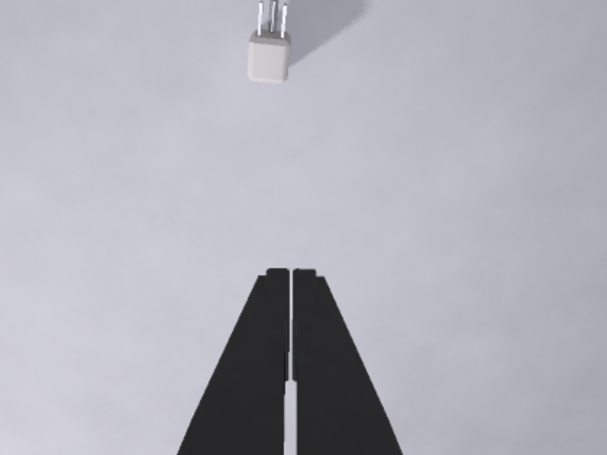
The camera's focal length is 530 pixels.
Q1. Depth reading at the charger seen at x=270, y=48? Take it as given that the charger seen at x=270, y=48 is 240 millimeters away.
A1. 240 millimeters

